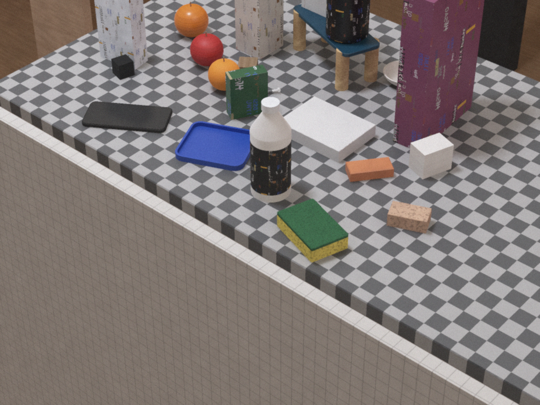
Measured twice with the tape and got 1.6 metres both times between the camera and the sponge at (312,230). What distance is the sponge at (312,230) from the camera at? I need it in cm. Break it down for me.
Distance ≈ 160.0 cm (given)
There's nothing to calculate: the depth is 160.0 cm.
